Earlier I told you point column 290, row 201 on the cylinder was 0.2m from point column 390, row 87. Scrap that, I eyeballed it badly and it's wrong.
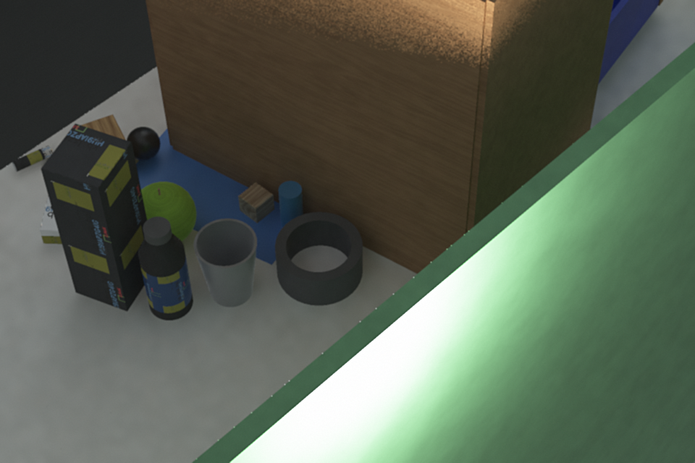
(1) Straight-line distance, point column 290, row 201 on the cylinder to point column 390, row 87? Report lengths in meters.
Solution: 0.26m
